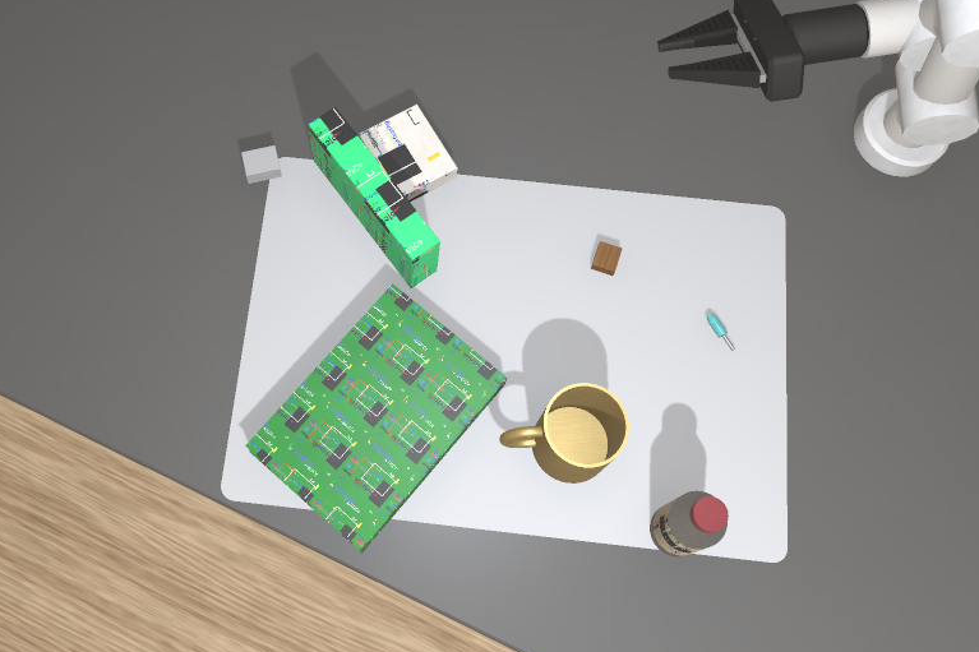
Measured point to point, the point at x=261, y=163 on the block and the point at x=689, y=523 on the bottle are 56.1 cm apart.
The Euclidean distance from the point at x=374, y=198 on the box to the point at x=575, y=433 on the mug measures 30.6 cm.
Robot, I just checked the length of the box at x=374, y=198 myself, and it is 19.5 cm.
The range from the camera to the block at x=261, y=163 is 122 cm.
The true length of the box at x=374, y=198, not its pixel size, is 19.5 cm.
